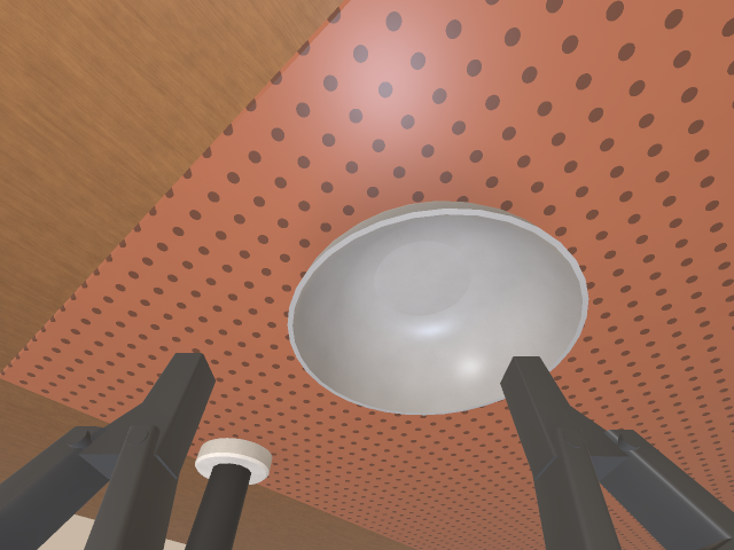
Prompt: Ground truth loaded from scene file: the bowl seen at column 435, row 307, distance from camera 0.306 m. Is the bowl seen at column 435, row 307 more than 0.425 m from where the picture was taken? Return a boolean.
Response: false

